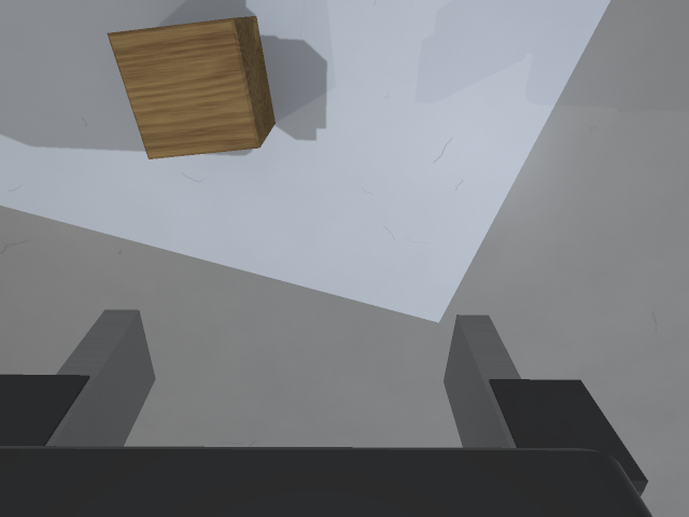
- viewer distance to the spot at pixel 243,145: 159 mm
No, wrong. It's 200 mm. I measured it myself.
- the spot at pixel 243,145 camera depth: 200 mm
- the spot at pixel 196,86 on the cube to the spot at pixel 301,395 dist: 248 mm
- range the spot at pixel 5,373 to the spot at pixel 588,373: 450 mm
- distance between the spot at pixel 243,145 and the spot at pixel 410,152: 100 mm
